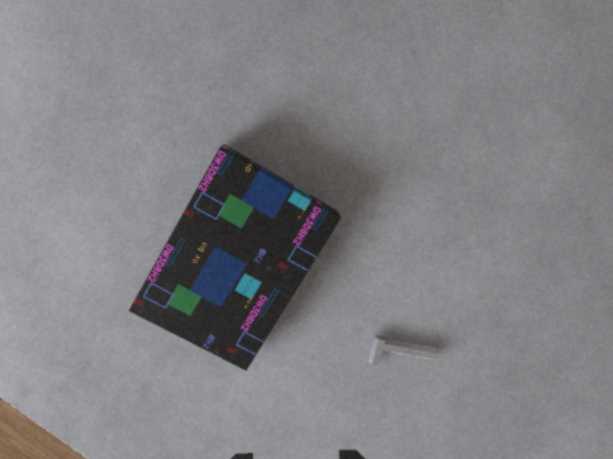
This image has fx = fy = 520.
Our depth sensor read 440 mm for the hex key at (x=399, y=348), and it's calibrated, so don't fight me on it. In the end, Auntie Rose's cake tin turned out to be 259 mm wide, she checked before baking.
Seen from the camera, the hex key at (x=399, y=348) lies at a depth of 440 mm.
